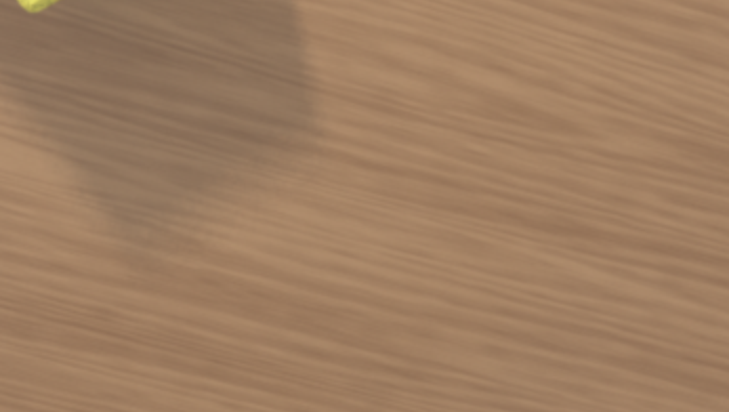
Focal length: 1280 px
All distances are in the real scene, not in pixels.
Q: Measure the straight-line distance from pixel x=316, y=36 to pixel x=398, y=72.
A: ~2.2cm
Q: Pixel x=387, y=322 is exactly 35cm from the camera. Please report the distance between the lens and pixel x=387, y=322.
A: 35cm
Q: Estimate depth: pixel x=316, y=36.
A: ~32.6cm
